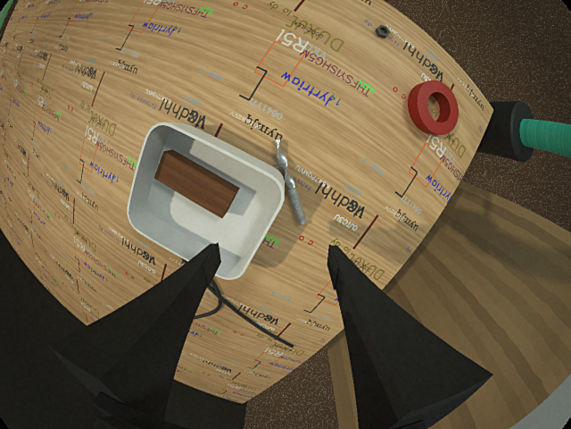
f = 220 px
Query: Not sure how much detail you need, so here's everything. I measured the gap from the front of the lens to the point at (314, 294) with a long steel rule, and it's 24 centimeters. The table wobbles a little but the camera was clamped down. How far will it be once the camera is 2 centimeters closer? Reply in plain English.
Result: Going by the figure you gave, it's 22 centimeters.
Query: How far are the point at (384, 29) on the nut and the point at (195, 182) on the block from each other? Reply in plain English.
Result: 22.7 centimeters
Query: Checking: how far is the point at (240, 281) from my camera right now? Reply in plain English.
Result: The depth is 23.4 centimeters.
